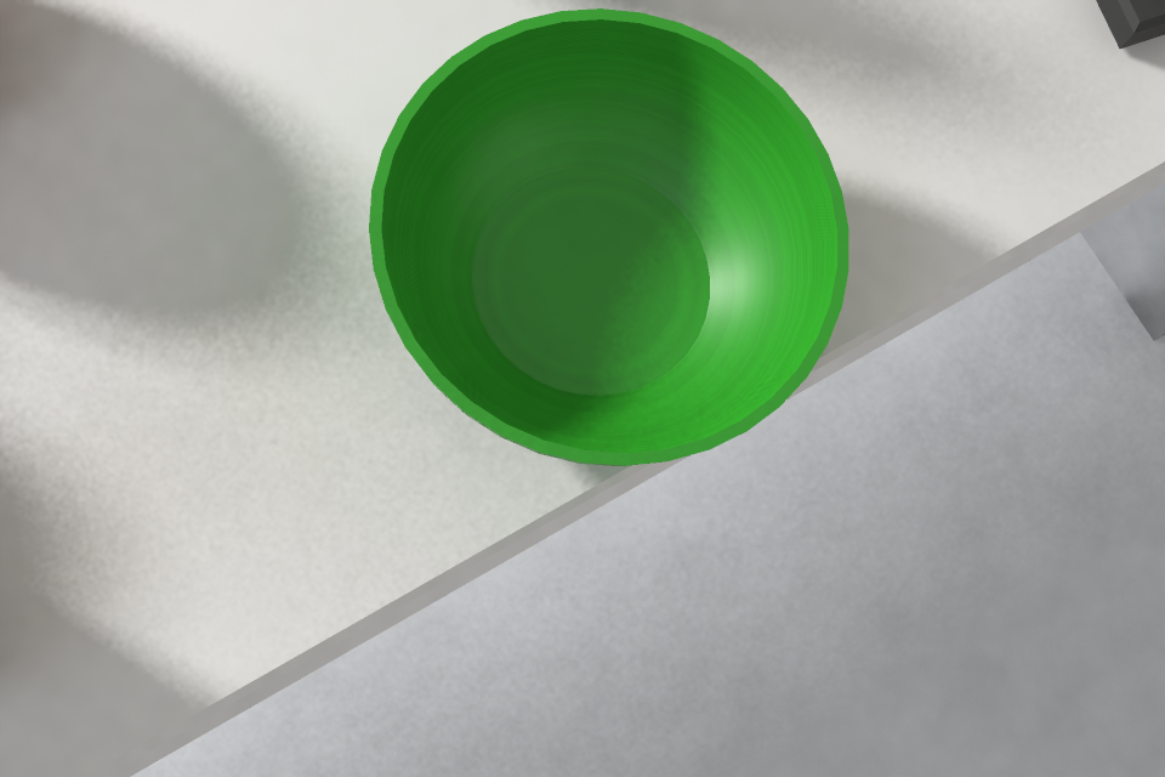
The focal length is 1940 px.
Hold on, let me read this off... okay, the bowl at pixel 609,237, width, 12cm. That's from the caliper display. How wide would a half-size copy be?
6cm
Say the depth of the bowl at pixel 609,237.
52.4cm
